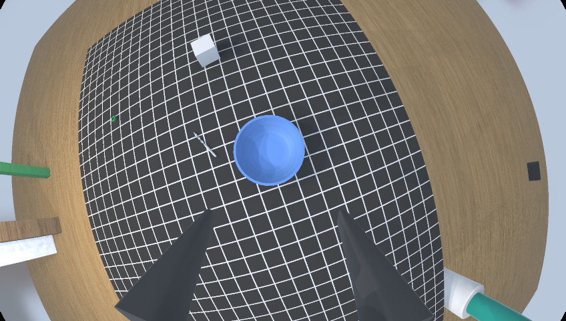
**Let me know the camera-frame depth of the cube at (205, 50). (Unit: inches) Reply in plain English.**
Roughly 9.6 in from the viewpoint.

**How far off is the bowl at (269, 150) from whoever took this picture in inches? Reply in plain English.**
Around 10.2 in.

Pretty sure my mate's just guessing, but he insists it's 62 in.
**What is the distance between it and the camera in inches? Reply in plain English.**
It's roughly 10.2 in from the lens.

